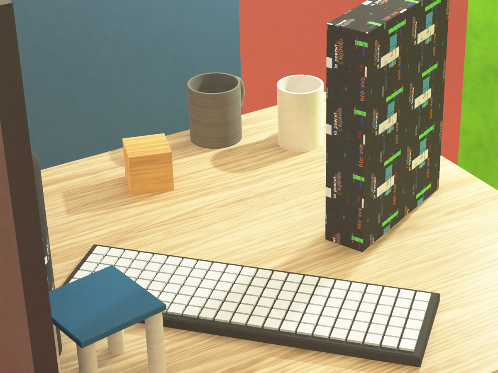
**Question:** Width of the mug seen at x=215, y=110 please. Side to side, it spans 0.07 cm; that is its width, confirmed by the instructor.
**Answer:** Roughly 0.07 m. The 0.07 cm figure must have the wrong number or unit.

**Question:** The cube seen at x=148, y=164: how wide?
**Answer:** About 0.06 m.

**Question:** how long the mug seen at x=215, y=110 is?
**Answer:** About 0.12 m.

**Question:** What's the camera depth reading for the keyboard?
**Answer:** About 1.4 m.

